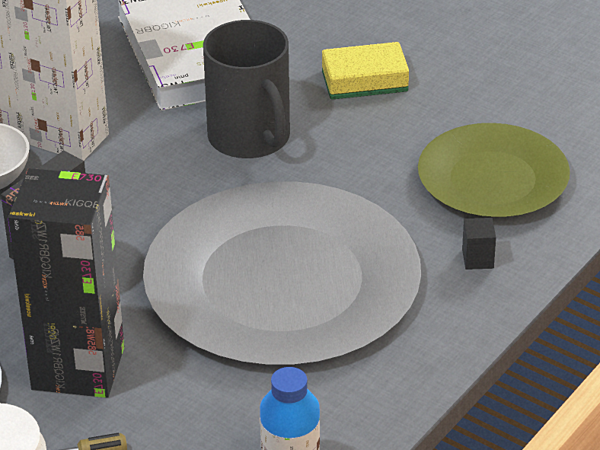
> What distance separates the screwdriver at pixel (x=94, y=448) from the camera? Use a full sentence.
The range from the camera to the screwdriver at pixel (x=94, y=448) is 174cm.
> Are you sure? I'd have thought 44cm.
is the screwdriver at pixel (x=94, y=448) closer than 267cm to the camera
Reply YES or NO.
YES.
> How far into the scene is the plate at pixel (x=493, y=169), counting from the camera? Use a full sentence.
The plate at pixel (x=493, y=169) sits 205cm from the camera.
